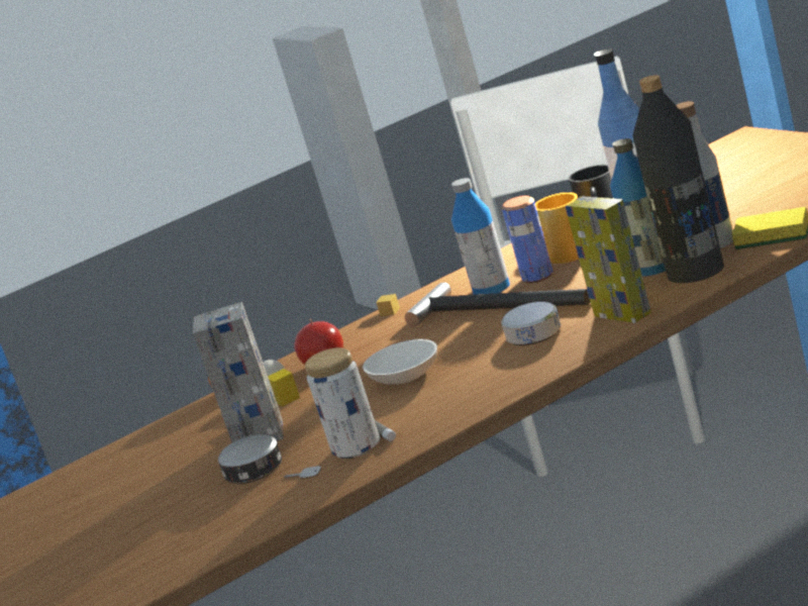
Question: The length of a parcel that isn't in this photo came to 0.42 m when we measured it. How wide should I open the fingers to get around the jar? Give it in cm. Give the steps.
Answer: Distance from the camera ≈ 226.7 cm
Edge pixels: (318, 411), (365, 395)
Apparent size = √((365 - 318)² + (411 - 395)²) = 50 px
Focal length ≈ 1680 px
True size = distance from the camera · apparent size / focal length = 226.7 · 50 / 1680 = 6.7 cm
